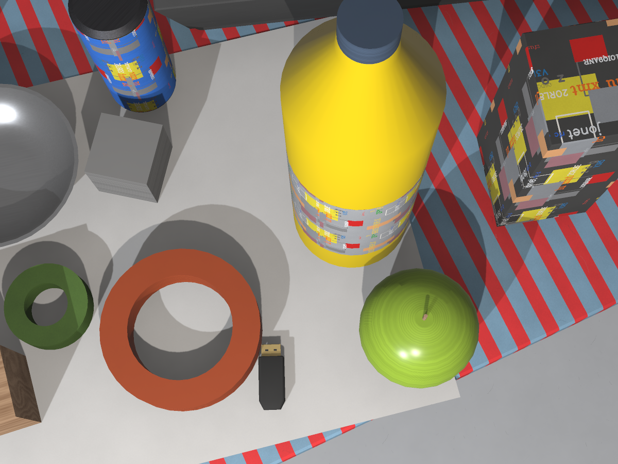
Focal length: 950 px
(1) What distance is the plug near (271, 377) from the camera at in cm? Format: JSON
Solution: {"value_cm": 68.4}
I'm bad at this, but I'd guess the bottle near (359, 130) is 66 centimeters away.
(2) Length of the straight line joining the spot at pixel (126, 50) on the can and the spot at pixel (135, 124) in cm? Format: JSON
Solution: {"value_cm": 6.9}
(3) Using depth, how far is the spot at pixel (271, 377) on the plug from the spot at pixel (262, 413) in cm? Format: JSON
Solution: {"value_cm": 2.7}
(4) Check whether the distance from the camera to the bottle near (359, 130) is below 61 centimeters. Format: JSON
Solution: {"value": true}
